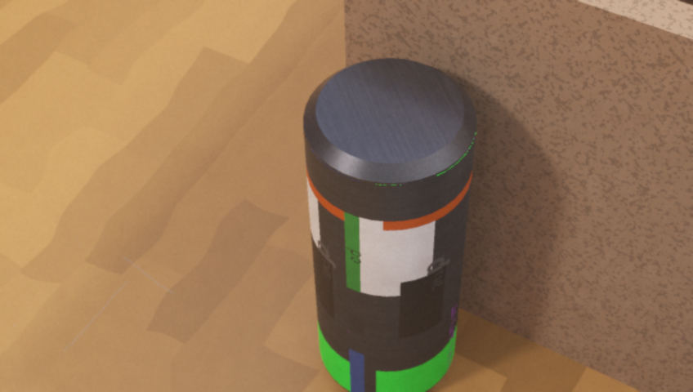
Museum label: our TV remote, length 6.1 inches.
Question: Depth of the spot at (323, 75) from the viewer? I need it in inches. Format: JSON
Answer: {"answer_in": 21.1}

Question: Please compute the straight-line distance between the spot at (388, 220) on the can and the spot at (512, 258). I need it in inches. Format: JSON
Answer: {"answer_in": 3.5}

